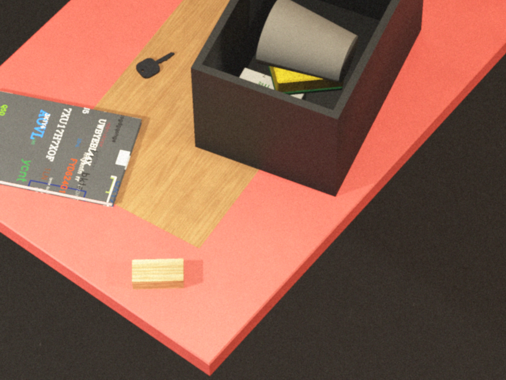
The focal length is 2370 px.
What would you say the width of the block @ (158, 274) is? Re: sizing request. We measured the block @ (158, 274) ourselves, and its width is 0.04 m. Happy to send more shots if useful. 0.04 m
